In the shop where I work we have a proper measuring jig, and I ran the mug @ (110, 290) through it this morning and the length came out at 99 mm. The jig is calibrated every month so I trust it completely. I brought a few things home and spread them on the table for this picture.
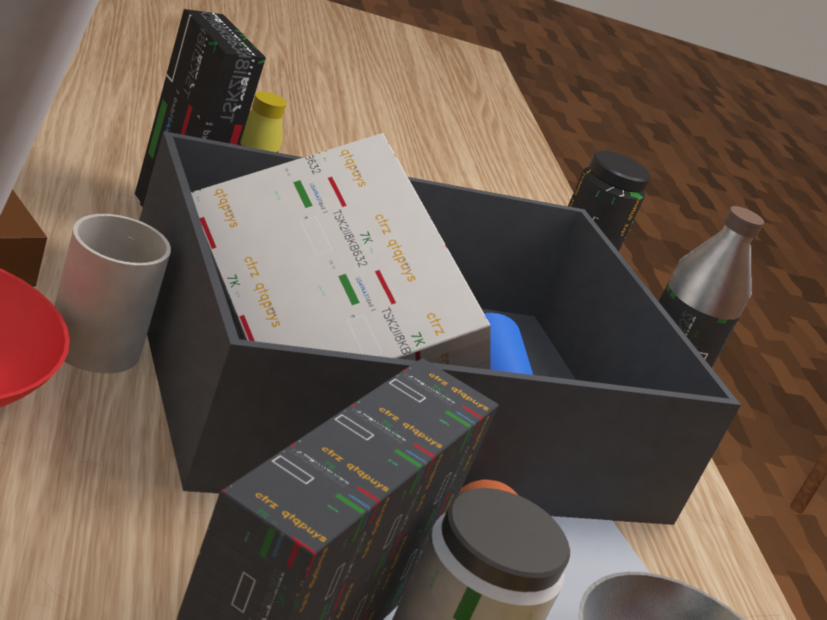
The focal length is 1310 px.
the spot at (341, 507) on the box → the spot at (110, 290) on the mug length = 286 mm.
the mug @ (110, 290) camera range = 787 mm.
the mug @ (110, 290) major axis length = 99 mm.
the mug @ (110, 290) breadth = 58 mm.
